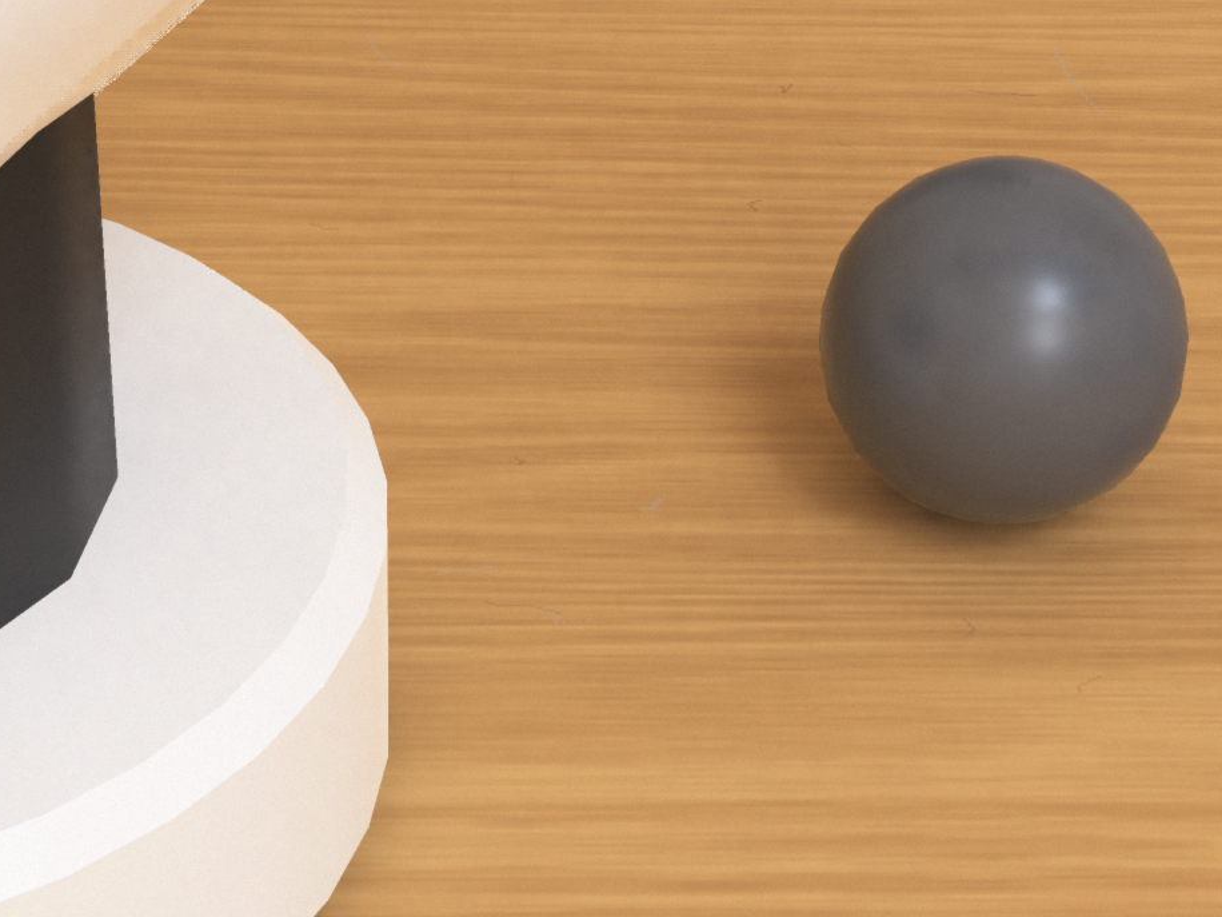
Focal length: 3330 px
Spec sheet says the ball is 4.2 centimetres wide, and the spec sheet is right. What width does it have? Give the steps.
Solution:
Actual size ≈ 4.2 cm (as stated)
There's nothing to calculate: the width is 4.2 cm.
